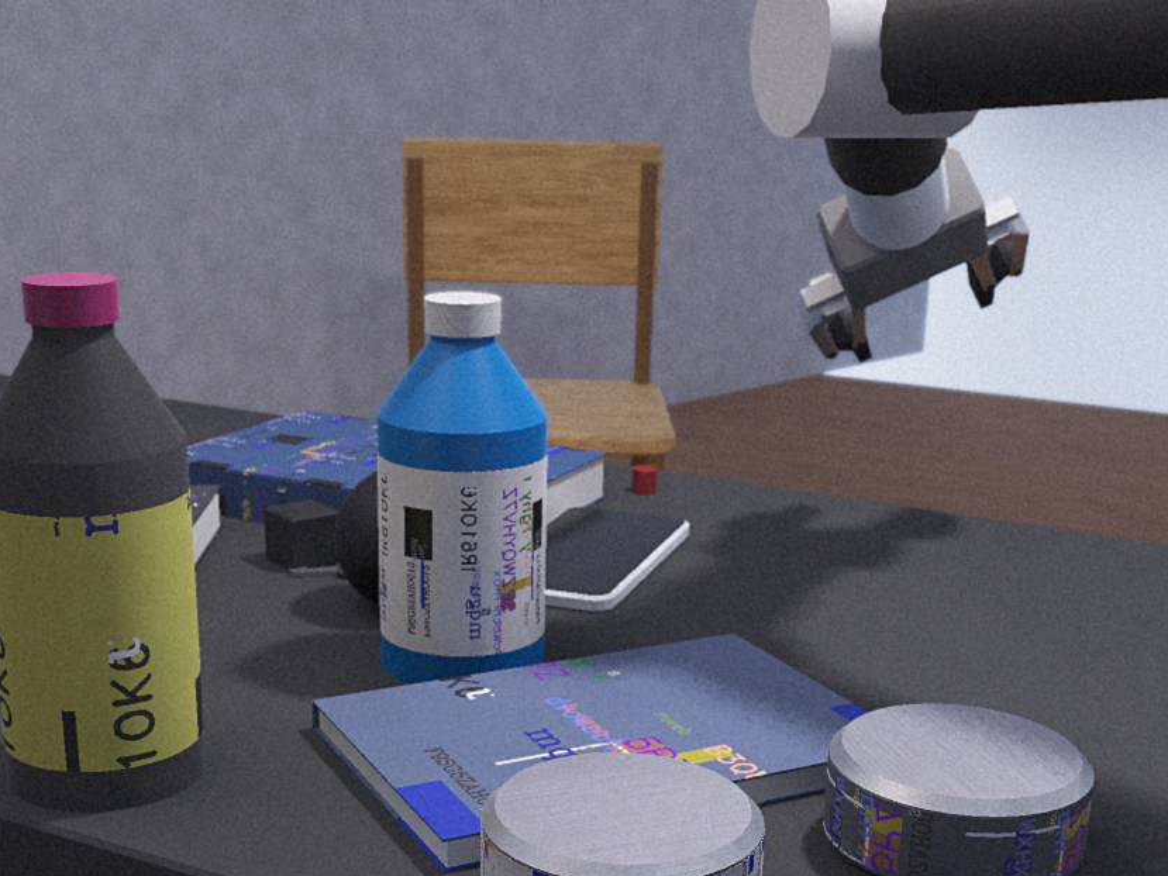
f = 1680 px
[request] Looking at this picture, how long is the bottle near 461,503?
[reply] Around 5.9 inches, longest side.
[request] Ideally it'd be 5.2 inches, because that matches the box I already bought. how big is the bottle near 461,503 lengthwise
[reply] 5.9 inches or so.
